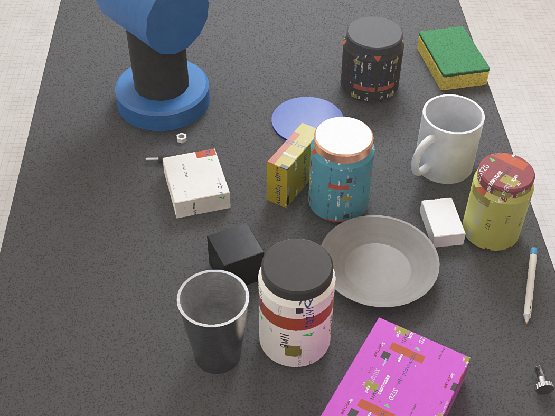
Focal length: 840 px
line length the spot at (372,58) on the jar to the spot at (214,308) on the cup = 17.7 in
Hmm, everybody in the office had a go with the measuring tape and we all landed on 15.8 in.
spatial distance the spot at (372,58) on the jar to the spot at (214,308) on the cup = 15.8 in
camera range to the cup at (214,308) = 31.4 in
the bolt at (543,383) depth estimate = 30.4 in
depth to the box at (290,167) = 35.7 in
